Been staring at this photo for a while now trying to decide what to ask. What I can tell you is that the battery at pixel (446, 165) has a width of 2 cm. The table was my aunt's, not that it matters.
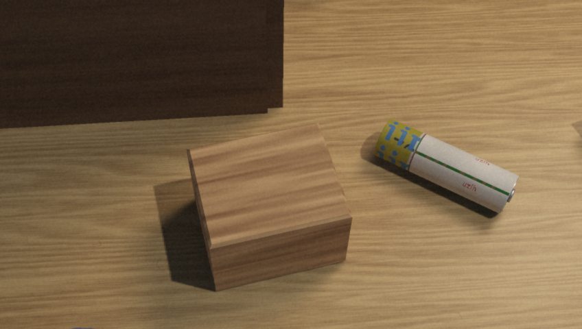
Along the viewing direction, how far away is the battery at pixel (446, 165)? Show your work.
Physical size = 2.0 cm (as stated)
Edge pixels: (437, 184), (454, 147)
Size in pixels = sqrt((454 - 437)^2 + (184 - 147)^2) = 41 px
Focal length: about 750 px
Depth = focal length * physical size / size in pixels = 750 * 2.0 / 41 = 36.6 cm
